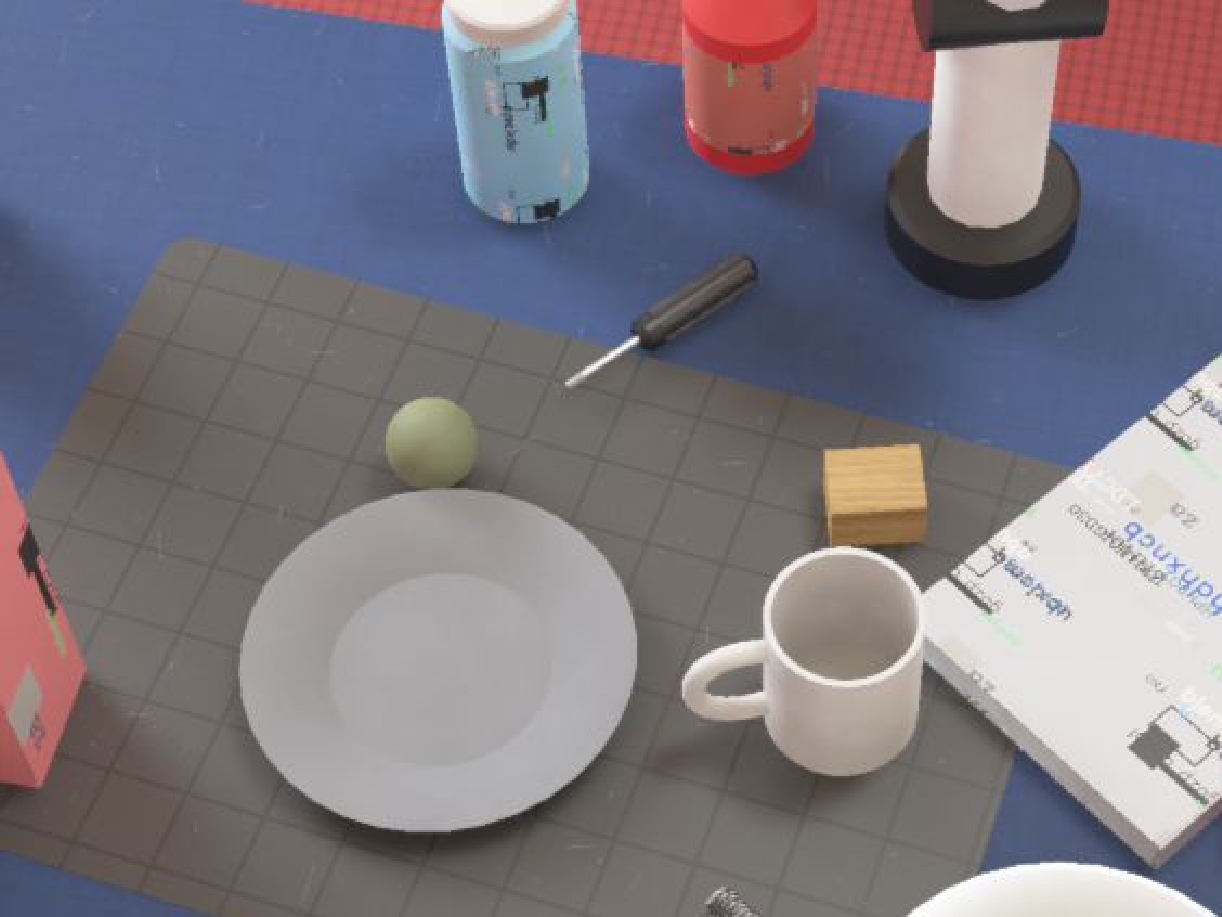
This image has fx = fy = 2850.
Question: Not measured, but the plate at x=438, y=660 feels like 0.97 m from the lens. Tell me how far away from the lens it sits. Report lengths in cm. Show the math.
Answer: Actual size ≈ 17.4 cm
Endpoints: (241, 661), (635, 661)
Size in pixels = 635 - 241 = 394 px
Distance = focal length · actual size / size in pixels = 2850 · 17.4 / 394 = 125.9 cm
